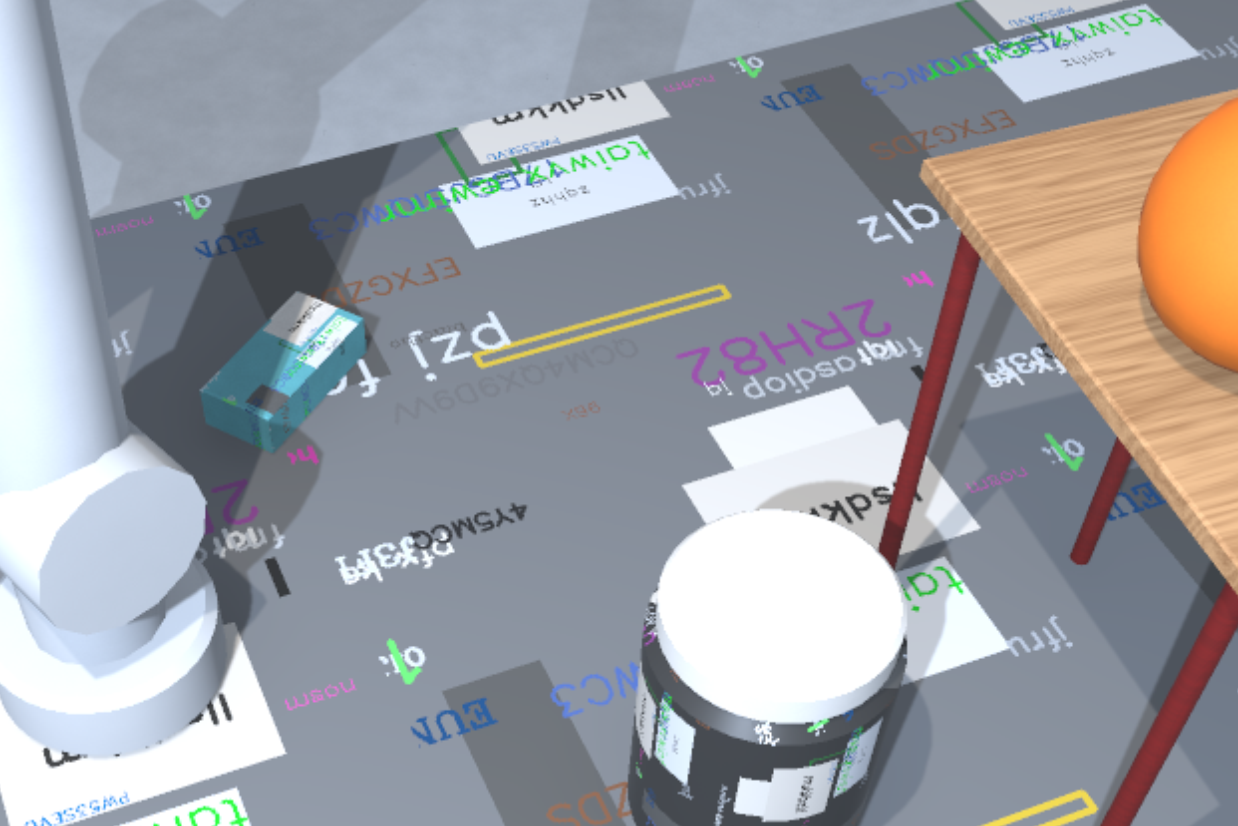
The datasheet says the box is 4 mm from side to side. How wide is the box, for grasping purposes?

It looks closer to 4 cm, so I'd double-check that 4 mm.

